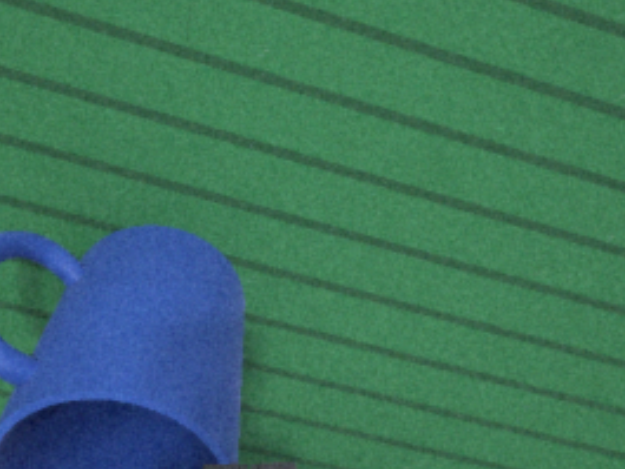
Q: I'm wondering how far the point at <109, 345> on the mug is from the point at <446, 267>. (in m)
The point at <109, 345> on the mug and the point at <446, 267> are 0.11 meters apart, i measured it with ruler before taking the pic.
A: Measured point to point, the point at <109, 345> on the mug and the point at <446, 267> are 0.11 meters apart.
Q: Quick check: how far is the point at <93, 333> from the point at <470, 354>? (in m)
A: The segment joining the point at <93, 333> and the point at <470, 354> has a length of 0.13 meters.
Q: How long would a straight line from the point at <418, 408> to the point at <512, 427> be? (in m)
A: As the crow flies, the point at <418, 408> to the point at <512, 427> is 0.036 meters.
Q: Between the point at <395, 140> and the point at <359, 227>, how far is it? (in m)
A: The point at <359, 227> and the point at <395, 140> are 0.028 meters apart.
